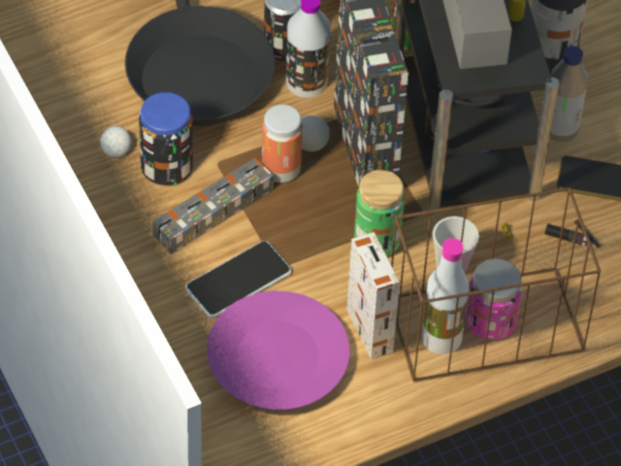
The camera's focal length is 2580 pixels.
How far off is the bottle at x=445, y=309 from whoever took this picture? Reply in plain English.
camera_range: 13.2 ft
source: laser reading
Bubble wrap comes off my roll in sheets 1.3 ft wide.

It's 13.2 ft away.

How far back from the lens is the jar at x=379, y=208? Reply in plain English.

The depth is 13.5 ft.

